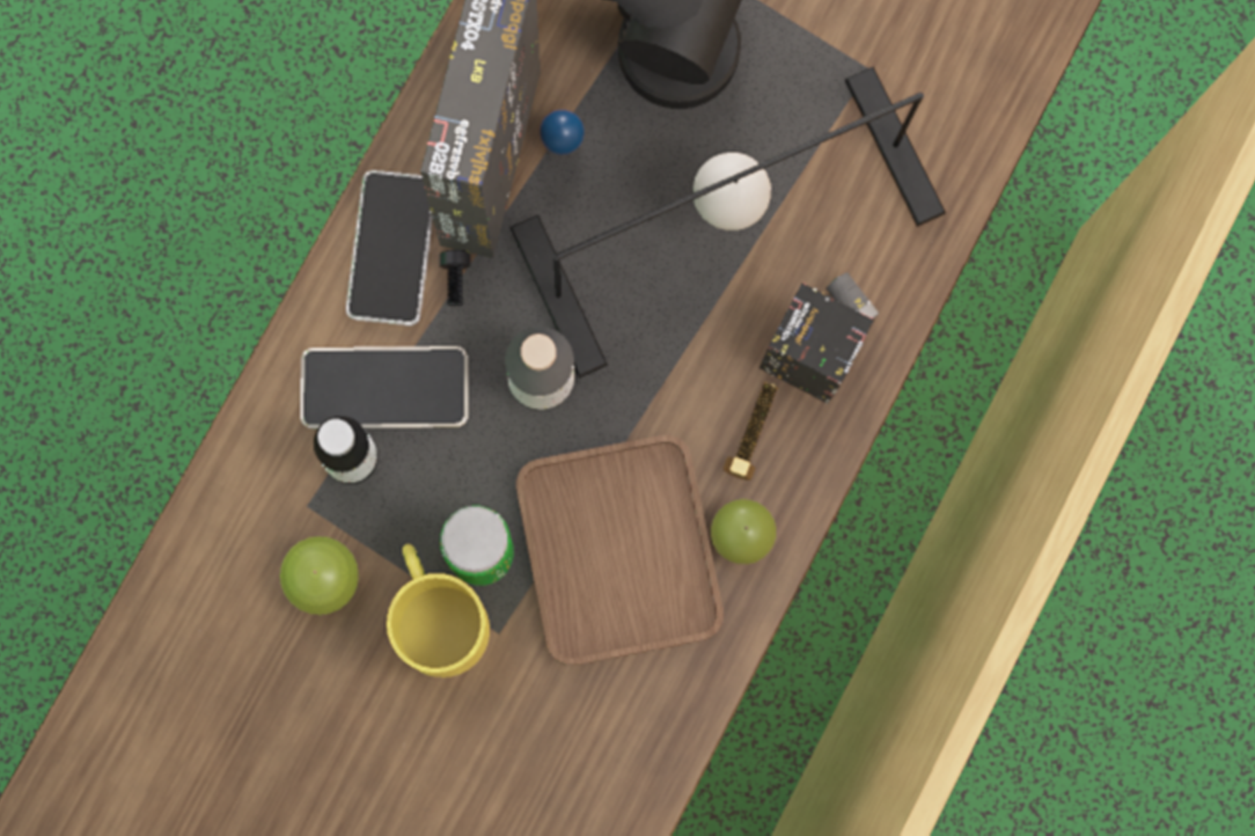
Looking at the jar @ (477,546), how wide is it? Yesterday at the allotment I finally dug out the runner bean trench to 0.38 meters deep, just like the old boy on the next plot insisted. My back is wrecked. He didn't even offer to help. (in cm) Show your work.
Distance from the camera ≈ 211.6 cm
Edges: (446, 561), (507, 530)
Span in pixels = sqrt((507 - 446)^2 + (561 - 530)^2) = 68 px
Focal length ≈ 2400 px
Physical span = distance from the camera * span in pixels / focal length = 211.6 * 68 / 2400 = 6.0 cm
